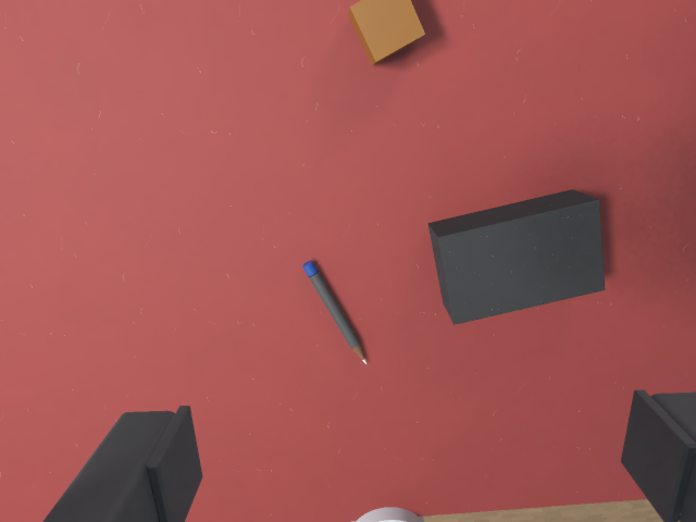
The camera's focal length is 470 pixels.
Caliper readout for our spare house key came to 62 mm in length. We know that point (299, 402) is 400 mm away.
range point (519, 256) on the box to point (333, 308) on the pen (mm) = 142
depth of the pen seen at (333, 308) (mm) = 363
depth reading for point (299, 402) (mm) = 400
